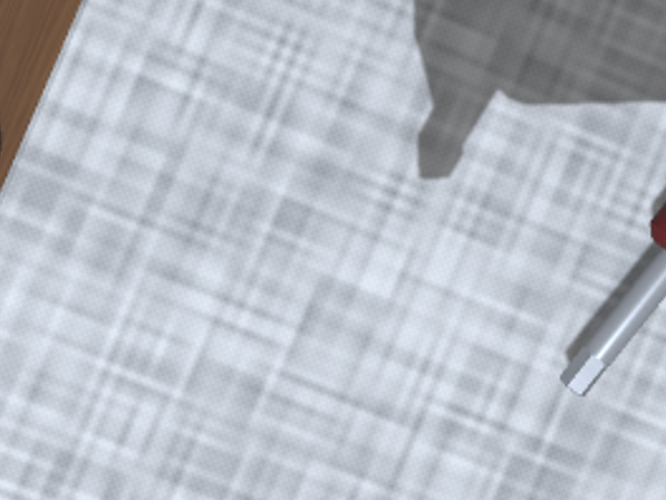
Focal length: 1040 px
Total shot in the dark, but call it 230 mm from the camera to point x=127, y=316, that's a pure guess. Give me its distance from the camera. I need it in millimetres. 272
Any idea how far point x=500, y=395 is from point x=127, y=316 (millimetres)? 95
